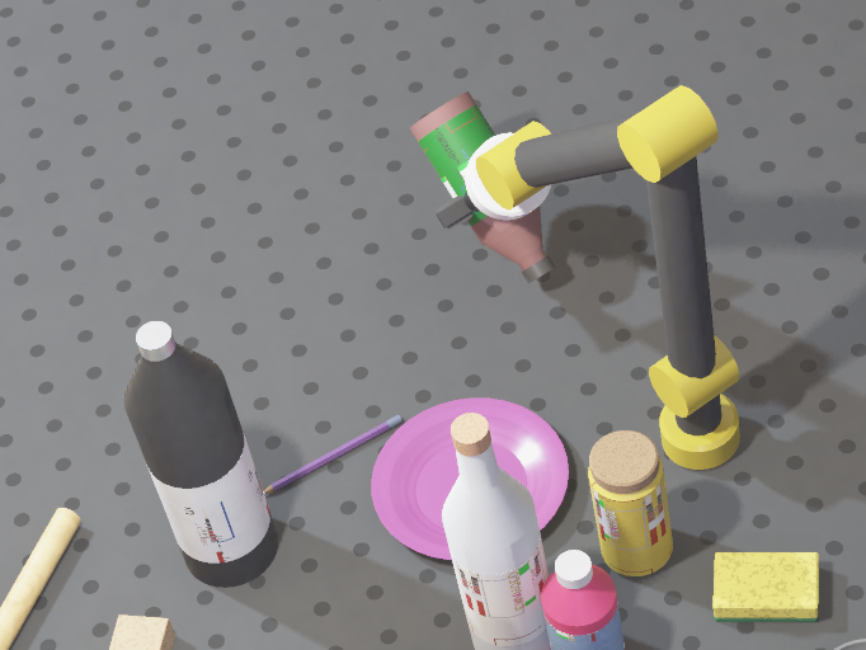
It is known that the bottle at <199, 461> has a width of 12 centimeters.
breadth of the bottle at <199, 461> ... 12 centimeters
